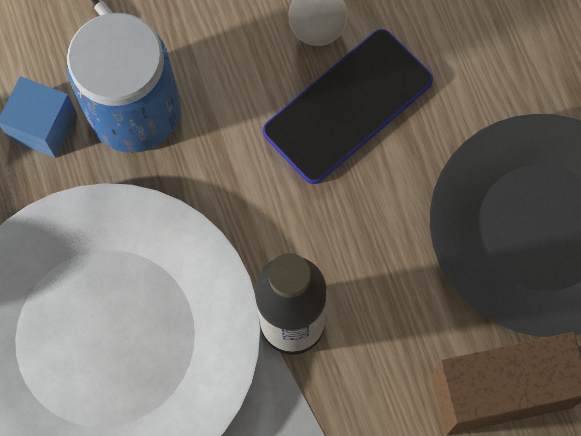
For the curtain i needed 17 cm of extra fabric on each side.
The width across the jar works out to 8.1 cm.
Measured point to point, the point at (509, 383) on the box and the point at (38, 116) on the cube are 45.5 cm apart.
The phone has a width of 7.4 cm.
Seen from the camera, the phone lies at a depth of 110.8 cm.
